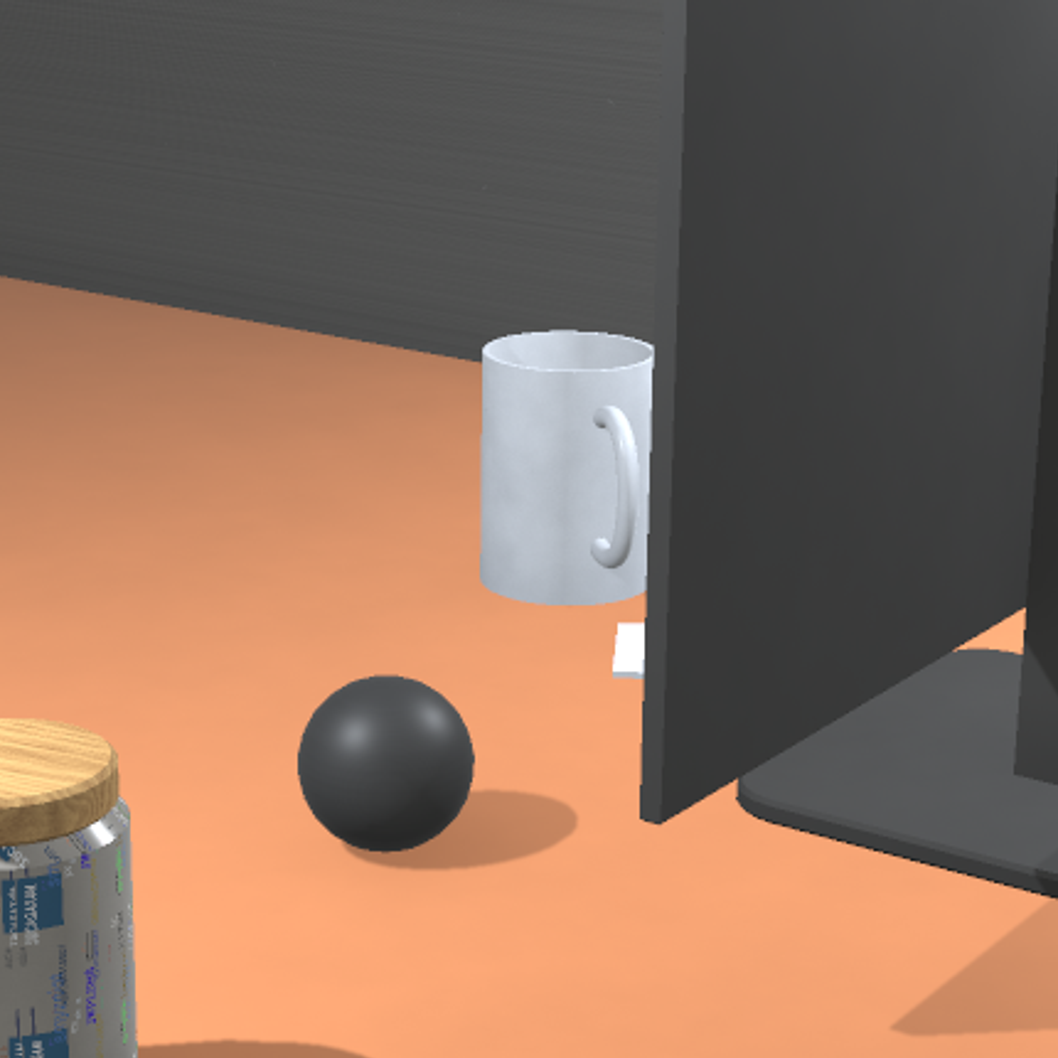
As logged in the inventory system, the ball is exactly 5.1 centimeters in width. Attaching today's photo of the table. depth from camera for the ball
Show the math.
Real size = 5.1 cm (as stated)
Opposite edges: (298, 762), (473, 762)
Apparent size = 473 - 298 = 175 px
Focal length ≈ 2850 px
Distance = focal length × real size / apparent size = 2850 × 5.1 / 175 = 83.1 cm
